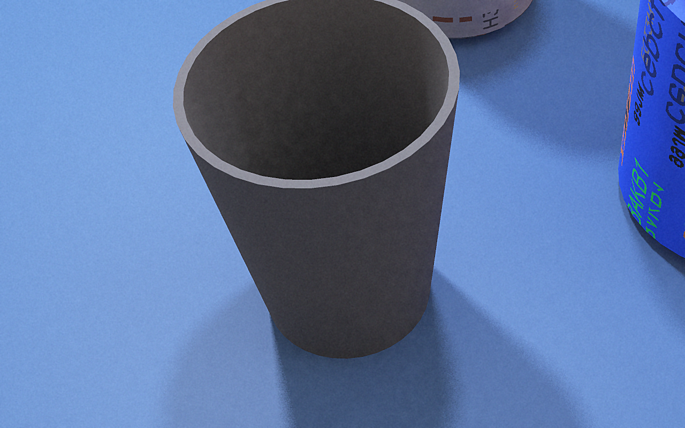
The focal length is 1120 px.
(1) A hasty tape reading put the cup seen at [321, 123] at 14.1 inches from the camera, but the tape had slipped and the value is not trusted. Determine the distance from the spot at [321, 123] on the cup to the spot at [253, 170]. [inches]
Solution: 1.1
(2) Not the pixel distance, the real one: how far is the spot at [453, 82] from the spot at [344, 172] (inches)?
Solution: 3.4
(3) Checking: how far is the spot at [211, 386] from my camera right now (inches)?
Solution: 14.8
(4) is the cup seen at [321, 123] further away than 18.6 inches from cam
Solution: no
